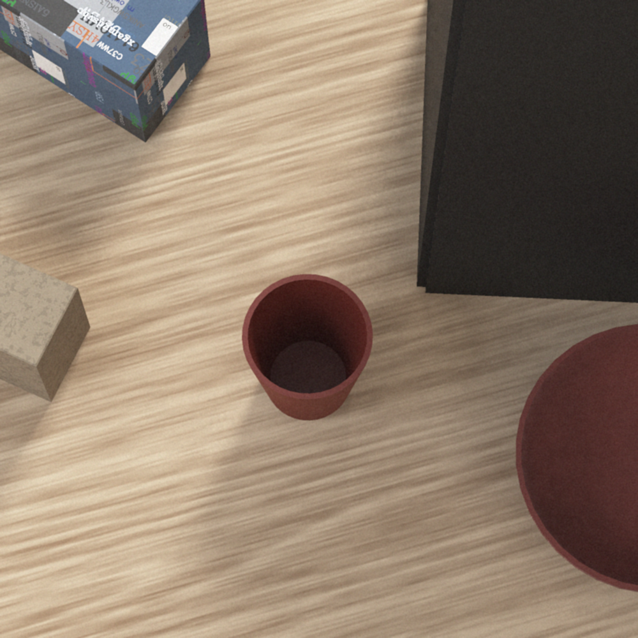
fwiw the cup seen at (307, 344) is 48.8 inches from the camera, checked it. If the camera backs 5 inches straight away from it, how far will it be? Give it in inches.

53.8 inches.

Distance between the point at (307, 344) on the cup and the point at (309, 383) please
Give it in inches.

0.9 inches.

